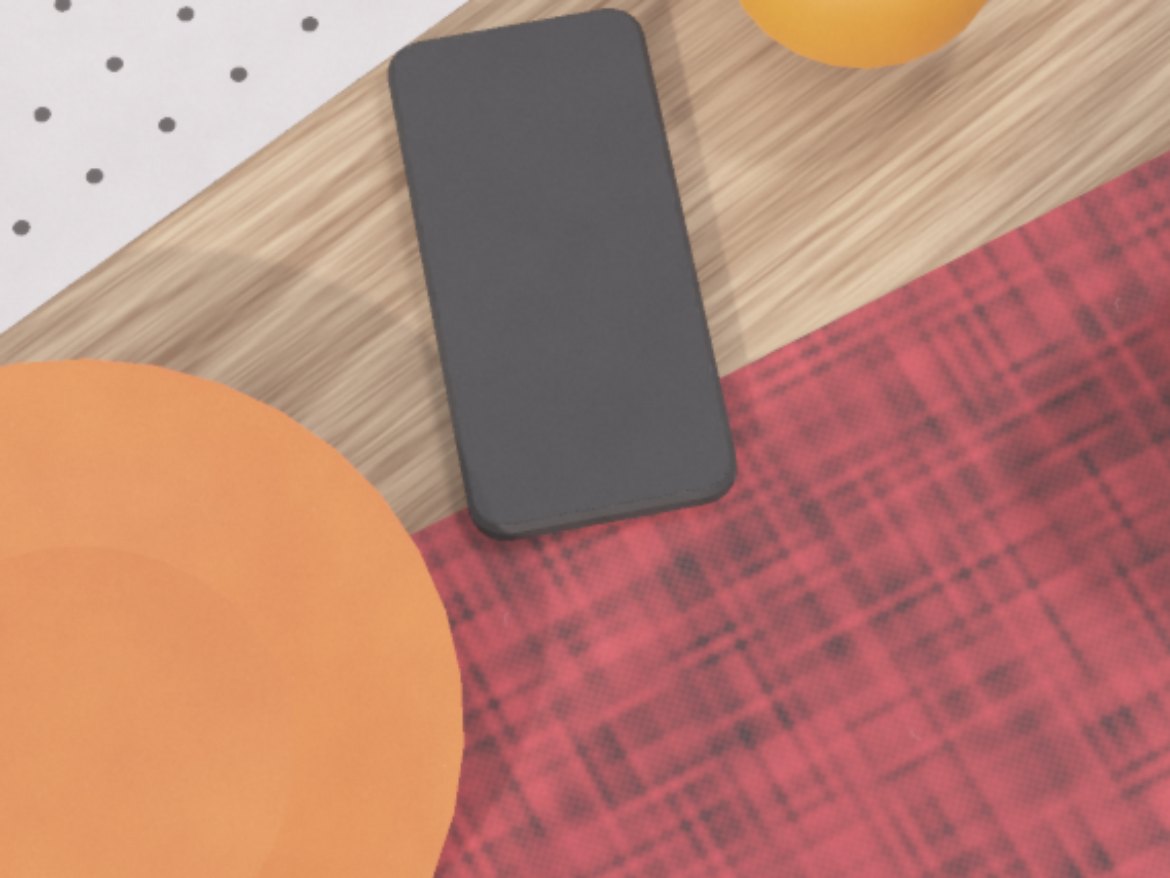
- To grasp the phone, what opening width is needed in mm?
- 69 millimeters.
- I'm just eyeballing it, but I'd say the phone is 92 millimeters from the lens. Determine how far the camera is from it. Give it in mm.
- 964 millimeters.
